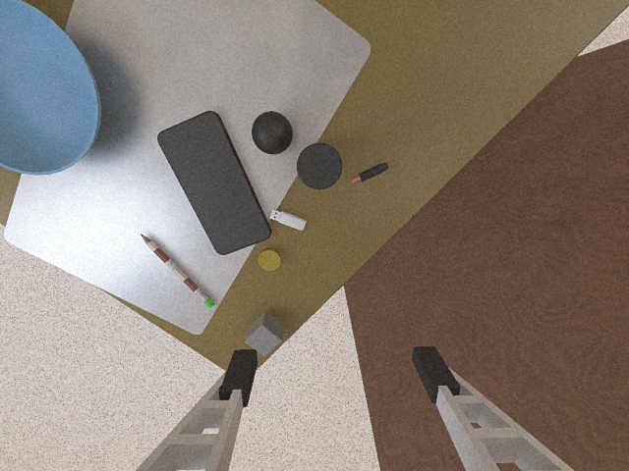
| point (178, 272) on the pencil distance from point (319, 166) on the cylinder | 24 centimetres. |
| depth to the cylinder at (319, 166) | 24 centimetres. |
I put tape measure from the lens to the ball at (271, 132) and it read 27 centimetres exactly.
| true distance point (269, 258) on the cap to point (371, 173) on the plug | 16 centimetres. |
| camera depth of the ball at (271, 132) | 27 centimetres. |
